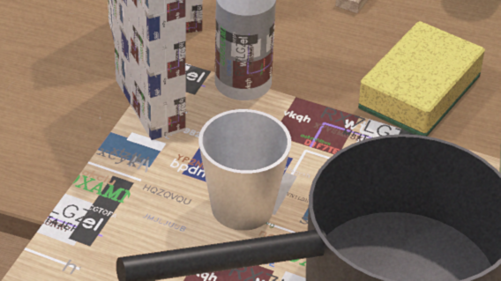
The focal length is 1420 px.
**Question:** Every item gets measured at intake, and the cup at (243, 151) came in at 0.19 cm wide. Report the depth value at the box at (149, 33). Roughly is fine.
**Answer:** 127 cm

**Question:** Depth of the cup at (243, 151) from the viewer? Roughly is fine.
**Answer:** 128 cm

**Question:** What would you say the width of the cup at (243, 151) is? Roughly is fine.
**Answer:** It looks closer to 7 cm, so I'd double-check that 0.19 cm.

